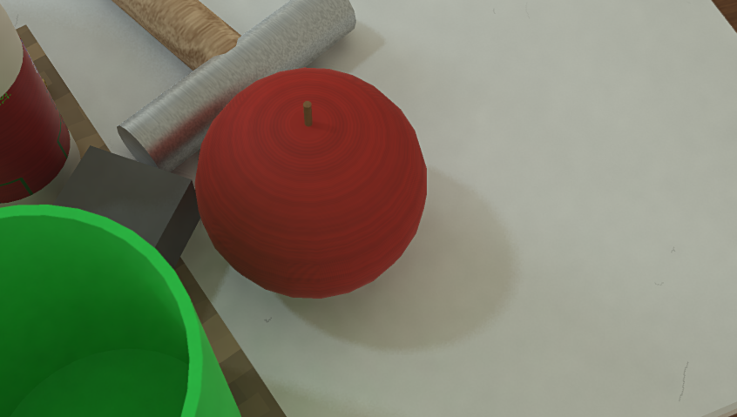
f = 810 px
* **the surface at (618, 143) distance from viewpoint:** 346 millimetres
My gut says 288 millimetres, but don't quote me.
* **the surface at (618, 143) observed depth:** 346 millimetres
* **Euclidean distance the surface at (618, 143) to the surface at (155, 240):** 196 millimetres
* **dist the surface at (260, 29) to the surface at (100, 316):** 139 millimetres
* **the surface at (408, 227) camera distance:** 271 millimetres
